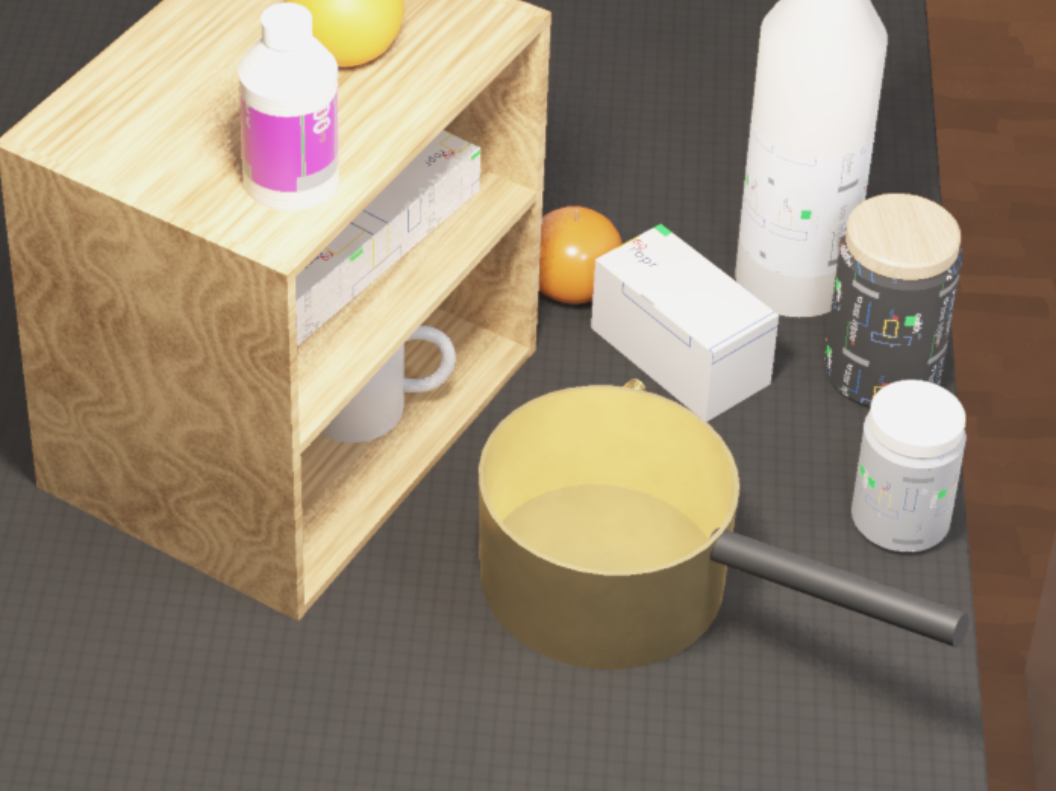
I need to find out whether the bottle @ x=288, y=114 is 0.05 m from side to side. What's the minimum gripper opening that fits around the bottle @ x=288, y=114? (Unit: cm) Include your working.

Distance from the camera ≈ 165.2 cm
Edges: (240, 107), (337, 105)
Apparent size = sqrt((337 - 240)^2 + (107 - 105)^2) = 97 px
Focal length ≈ 2750 px
Real size = distance from the camera * apparent size / focal length = 165.2 * 97 / 2750 = 5.8 cm
